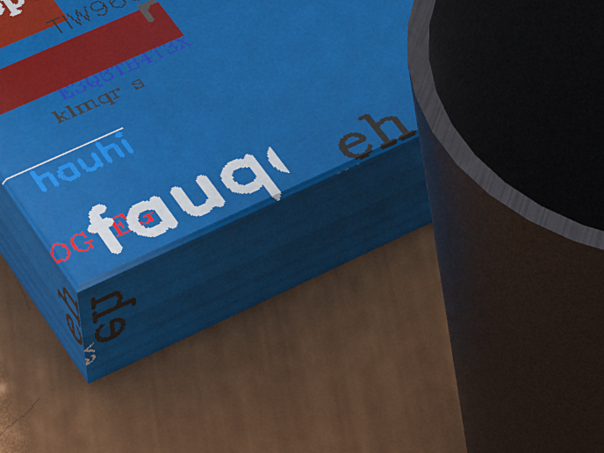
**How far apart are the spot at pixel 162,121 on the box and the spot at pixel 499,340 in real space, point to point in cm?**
9.7

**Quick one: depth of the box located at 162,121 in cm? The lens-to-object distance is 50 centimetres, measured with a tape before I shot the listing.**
50

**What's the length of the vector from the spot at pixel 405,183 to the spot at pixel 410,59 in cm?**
10

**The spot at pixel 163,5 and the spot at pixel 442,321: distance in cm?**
7.7

